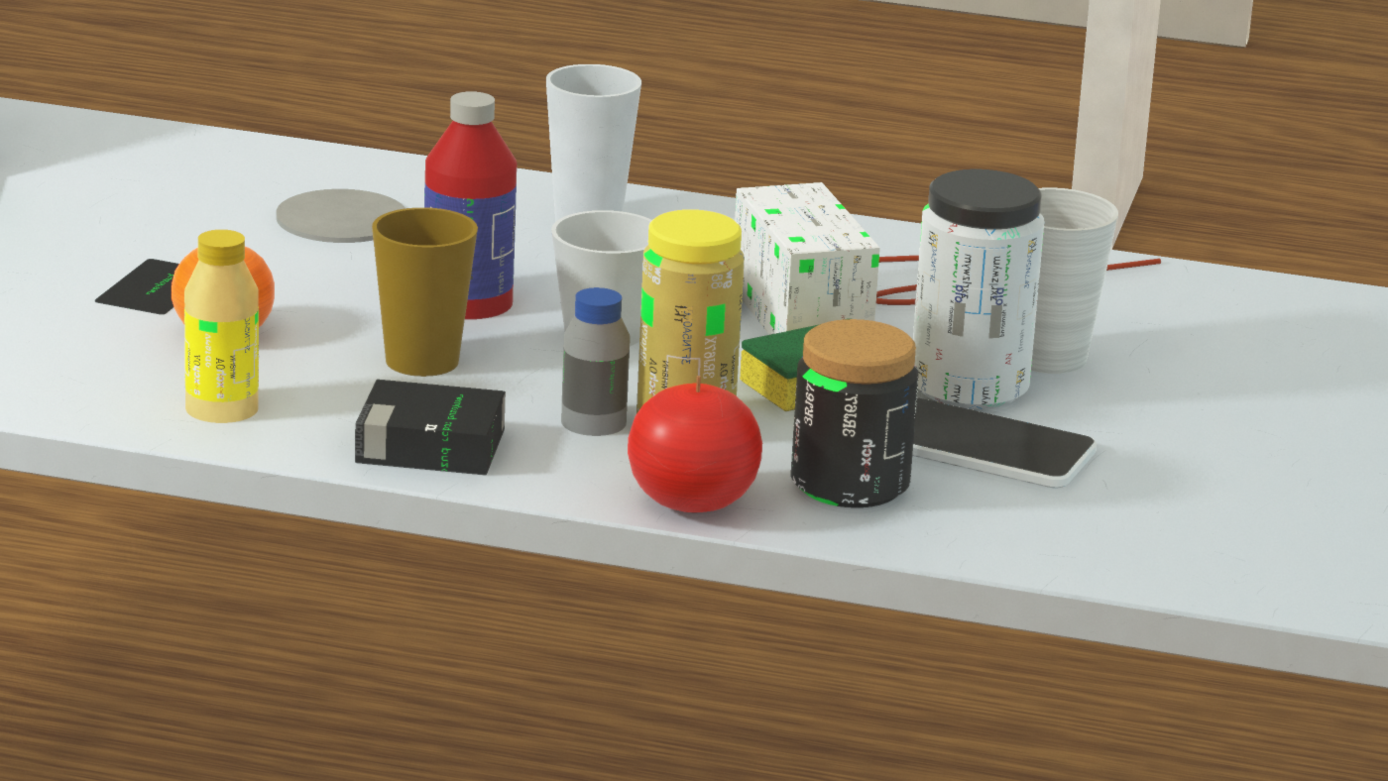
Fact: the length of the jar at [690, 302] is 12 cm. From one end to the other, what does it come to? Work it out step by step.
Physical size = 12.0 cm (as stated)
No estimate is needed, so the answer is 12.0 cm.
